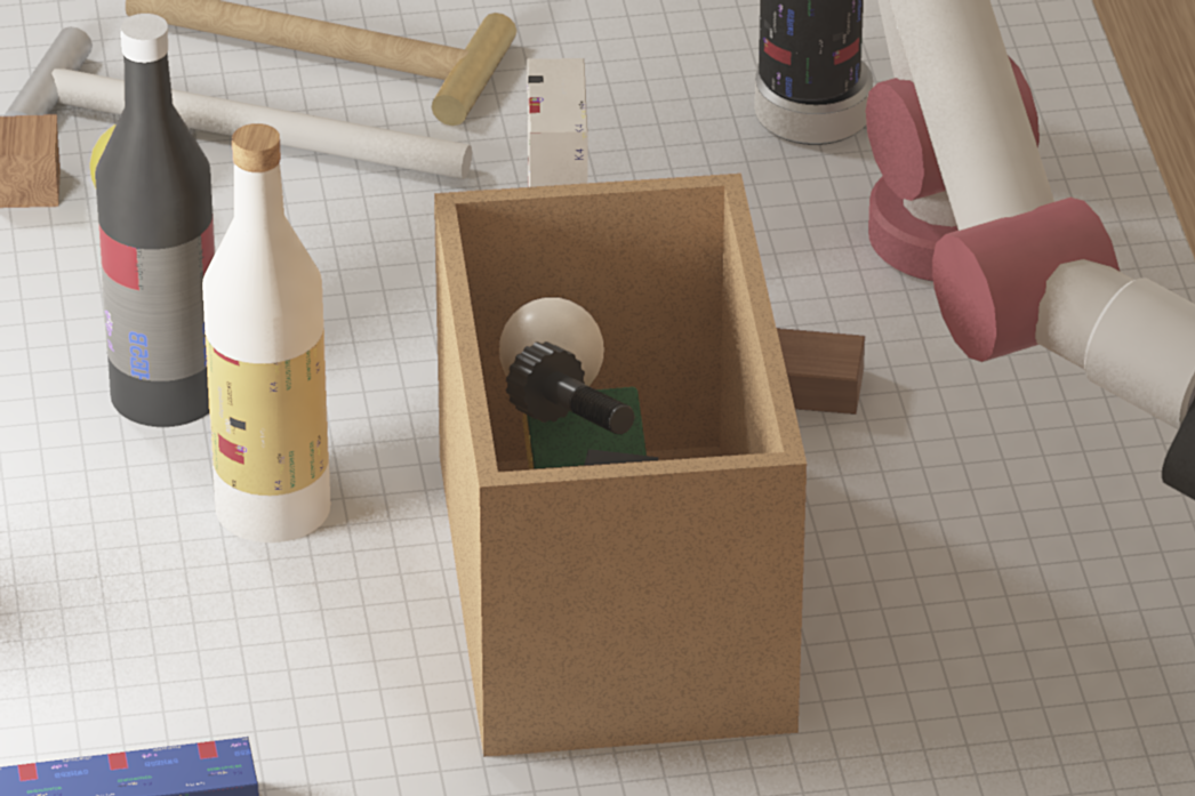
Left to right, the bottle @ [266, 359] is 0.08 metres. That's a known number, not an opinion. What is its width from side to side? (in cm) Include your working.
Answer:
True span = 8.0 cm (given)
So the width is 8.0 cm.
